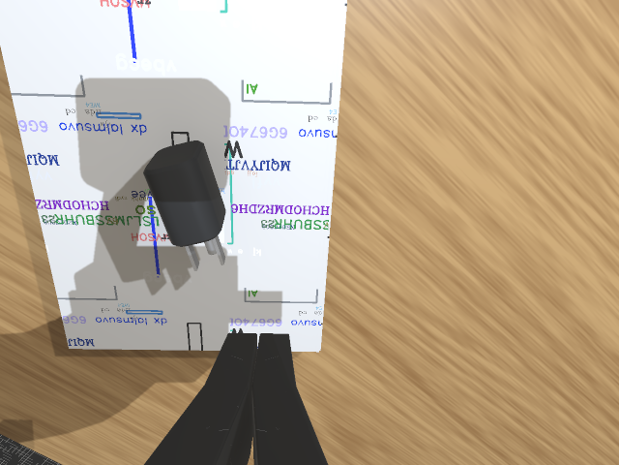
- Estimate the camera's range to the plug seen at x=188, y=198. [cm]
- 19.7 centimetres
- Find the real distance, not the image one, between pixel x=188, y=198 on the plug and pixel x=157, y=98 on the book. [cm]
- 4.9 centimetres
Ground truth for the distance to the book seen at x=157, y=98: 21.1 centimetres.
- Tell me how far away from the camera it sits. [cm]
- 21.1 centimetres
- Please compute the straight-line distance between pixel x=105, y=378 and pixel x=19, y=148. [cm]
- 14.8 centimetres
